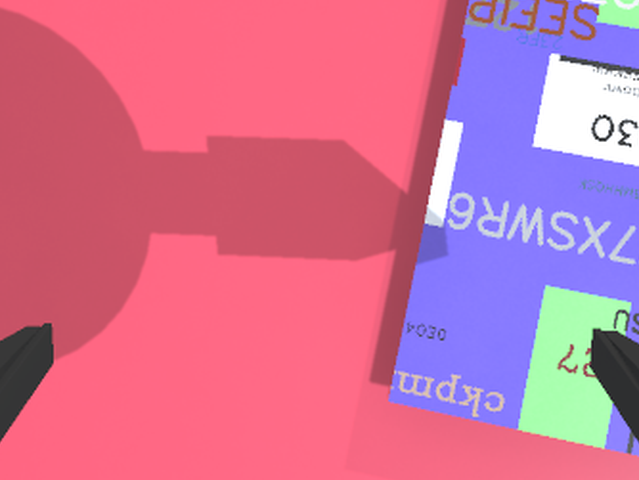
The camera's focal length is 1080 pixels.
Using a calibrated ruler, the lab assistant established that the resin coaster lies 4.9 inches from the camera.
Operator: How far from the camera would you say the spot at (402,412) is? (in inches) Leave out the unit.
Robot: 8.6
